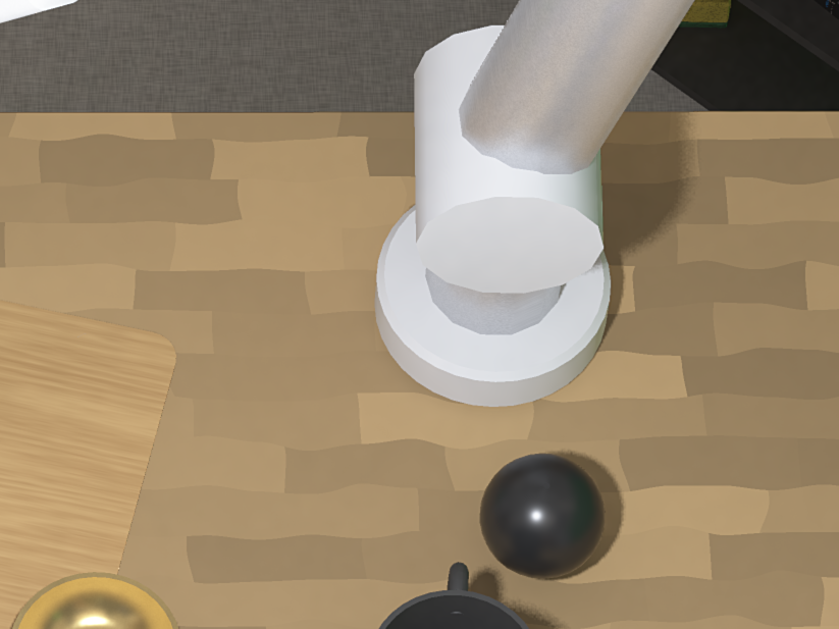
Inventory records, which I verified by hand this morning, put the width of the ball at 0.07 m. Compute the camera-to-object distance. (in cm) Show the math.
Physical span = 7.0 cm, as given
Edge pixels: (498, 472), (587, 560)
Apparent span = √((587 - 498)² + (560 - 472)²) = 125 px
Focal length ≈ 5100 px
Distance from the camera = focal length × physical span / apparent span = 5100 × 7.0 / 125 = 285.6 cm
